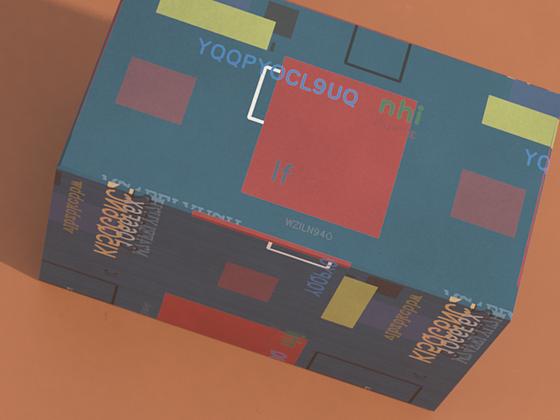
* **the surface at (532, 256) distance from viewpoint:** 538 millimetres
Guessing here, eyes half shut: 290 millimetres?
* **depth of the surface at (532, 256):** 538 millimetres
